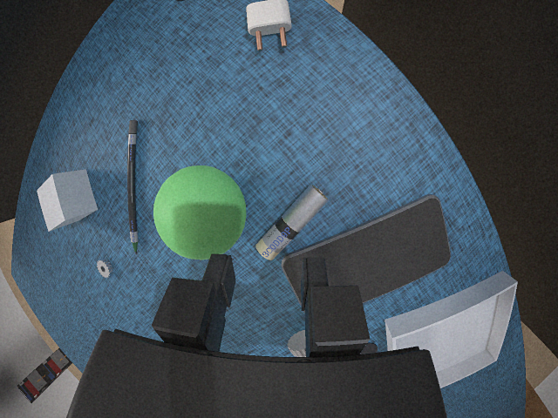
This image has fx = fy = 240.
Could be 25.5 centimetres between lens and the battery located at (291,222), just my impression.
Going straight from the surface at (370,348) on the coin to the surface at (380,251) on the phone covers 11.8 centimetres.
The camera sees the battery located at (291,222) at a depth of 17.2 centimetres.
